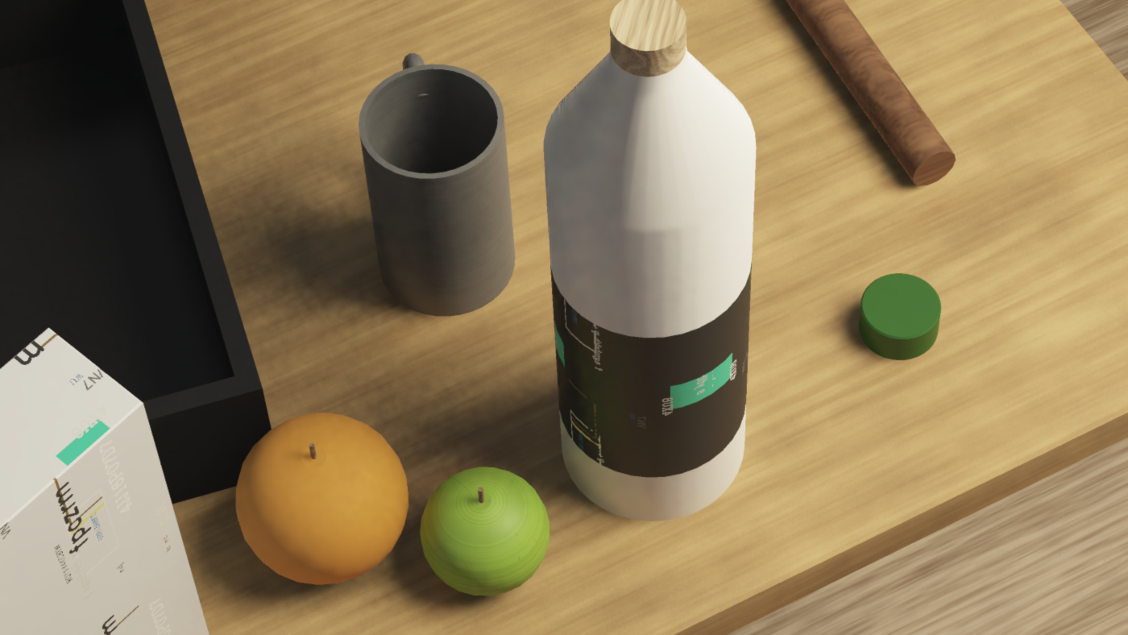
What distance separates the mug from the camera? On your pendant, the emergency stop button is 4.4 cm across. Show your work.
Physical size ≈ 6.7 cm
Endpoints: (368, 190), (508, 178)
Size in pixels = √((508 - 368)² + (190 - 178)²) = 141 px
Focal length ≈ 2840 px
Distance = focal length × physical size / size in pixels = 2840 × 6.7 / 141 = 135.0 cm
